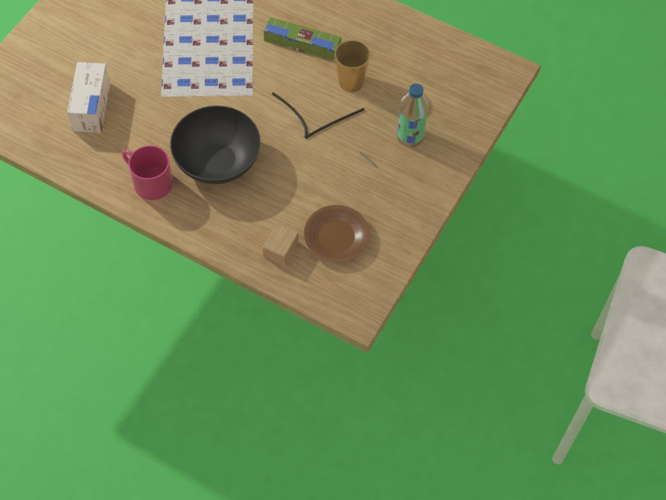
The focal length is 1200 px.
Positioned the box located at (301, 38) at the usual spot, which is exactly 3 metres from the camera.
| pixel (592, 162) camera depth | 3.81 metres |
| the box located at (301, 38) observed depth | 3 metres |
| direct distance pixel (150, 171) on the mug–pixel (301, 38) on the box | 0.52 metres |
